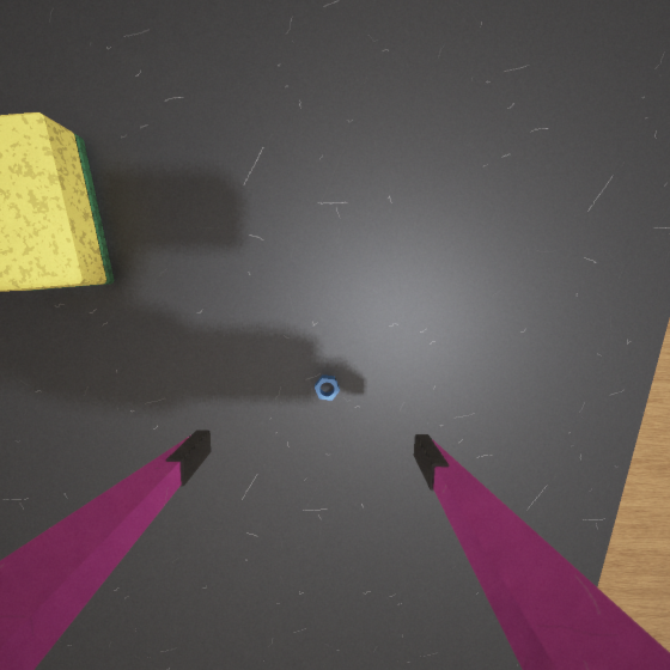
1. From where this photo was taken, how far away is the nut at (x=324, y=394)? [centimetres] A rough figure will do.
21cm
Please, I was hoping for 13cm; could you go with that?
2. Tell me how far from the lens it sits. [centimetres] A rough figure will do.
21cm
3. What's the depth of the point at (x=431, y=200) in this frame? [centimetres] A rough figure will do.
19cm
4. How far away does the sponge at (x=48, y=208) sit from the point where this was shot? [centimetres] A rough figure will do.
16cm
